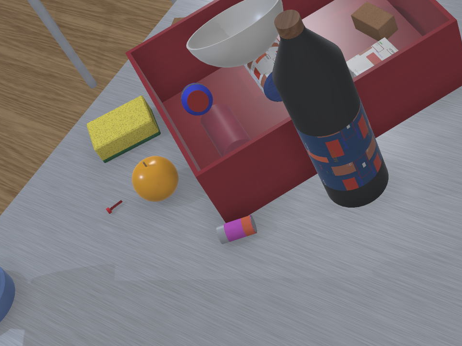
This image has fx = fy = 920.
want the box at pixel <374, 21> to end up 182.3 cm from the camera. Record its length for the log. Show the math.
Distance: about 139.5 cm
Edge pixels: (355, 11), (394, 32)
Size in pixels = sqrt((394 - 355)^2 + (32 - 11)^2) = 44 px
Physical size = distance * size in pixels / focal length = 139.5 * 44 / 920 = 6.7 cm
